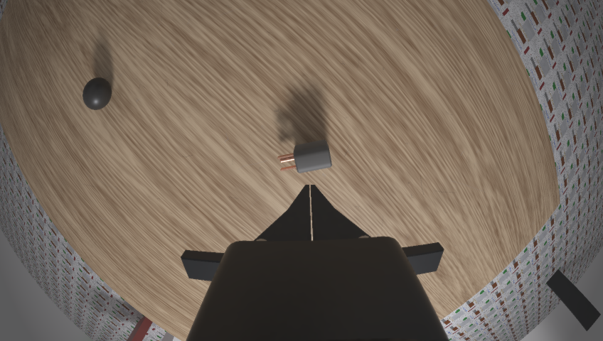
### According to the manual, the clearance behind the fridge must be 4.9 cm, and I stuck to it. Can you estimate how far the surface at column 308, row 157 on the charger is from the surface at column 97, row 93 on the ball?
26.7 cm

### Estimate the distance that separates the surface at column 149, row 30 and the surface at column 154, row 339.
245.1 cm

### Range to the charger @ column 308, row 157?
21.2 cm

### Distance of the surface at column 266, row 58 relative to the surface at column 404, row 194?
22 cm

